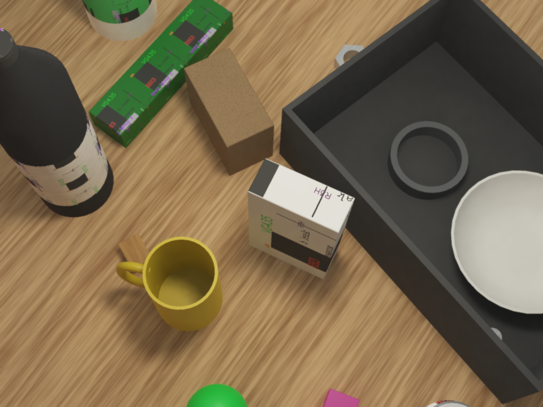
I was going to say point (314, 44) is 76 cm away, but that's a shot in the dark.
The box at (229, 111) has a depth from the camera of 87.9 cm.
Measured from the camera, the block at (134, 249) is 89.5 cm away.
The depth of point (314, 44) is 100.8 cm.
